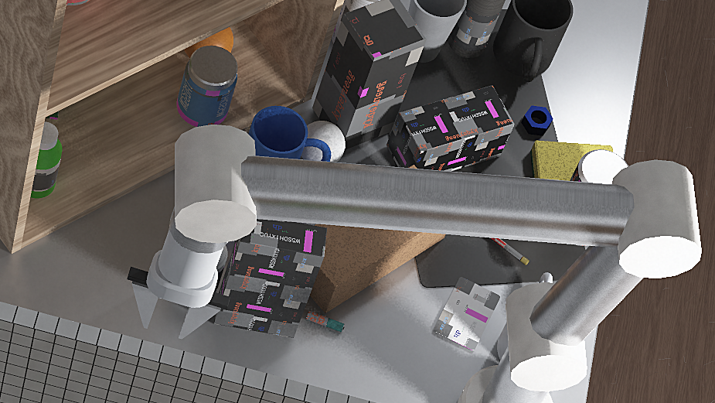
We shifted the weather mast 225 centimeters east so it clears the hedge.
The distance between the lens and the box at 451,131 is 315 centimeters.
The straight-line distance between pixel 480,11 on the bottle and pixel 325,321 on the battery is 45 centimeters.
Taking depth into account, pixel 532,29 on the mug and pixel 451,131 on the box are 18 centimeters apart.
